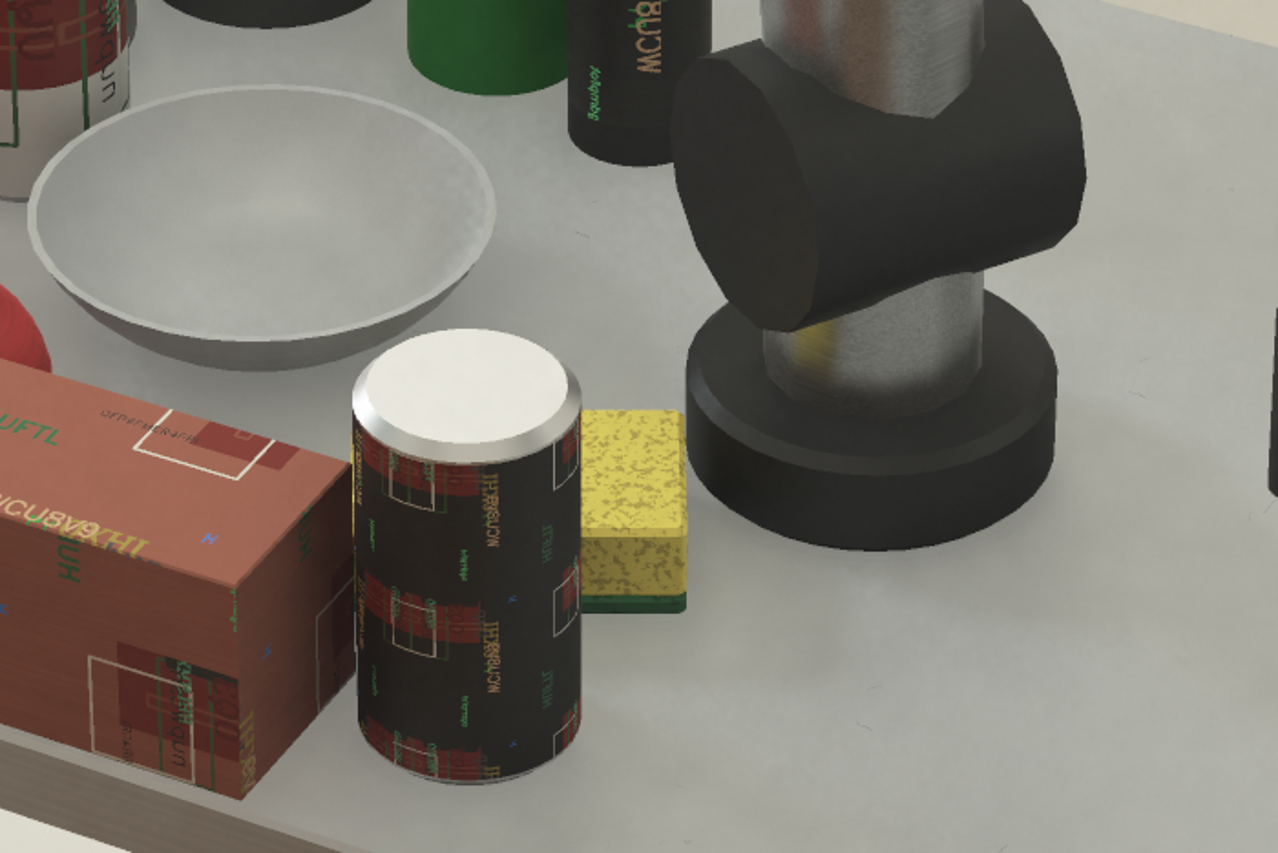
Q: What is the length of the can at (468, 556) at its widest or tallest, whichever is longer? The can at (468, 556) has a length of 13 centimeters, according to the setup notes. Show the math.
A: Physical size ~ 13.0 cm, as given
No estimate is needed, so the answer is 13.0 cm.
